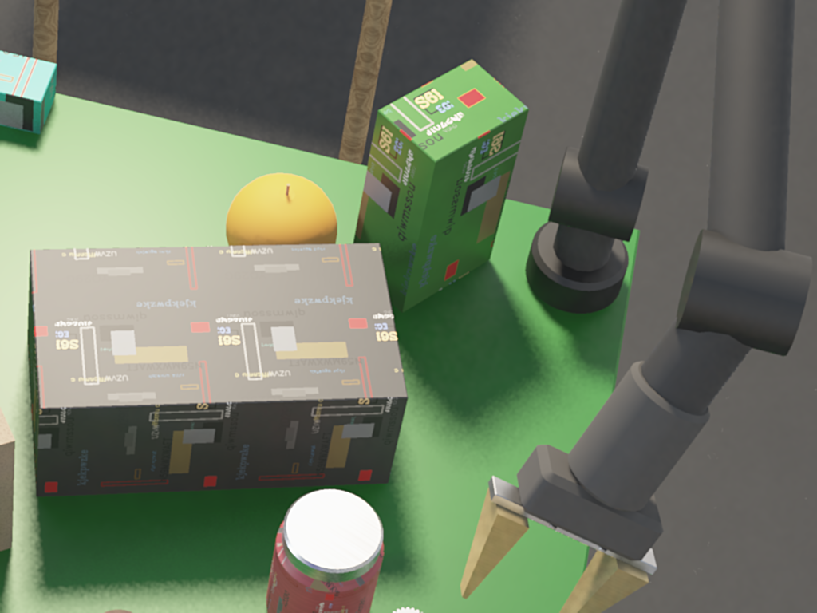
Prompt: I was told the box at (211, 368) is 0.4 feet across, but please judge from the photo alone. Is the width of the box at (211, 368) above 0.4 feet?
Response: yes

